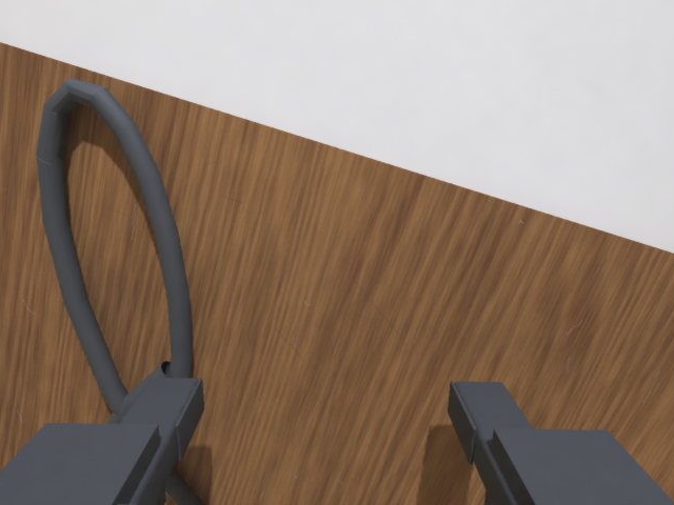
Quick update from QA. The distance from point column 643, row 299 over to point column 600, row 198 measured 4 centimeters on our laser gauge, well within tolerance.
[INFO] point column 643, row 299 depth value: 16 centimeters.
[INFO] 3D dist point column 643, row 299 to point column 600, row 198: 4 centimeters.
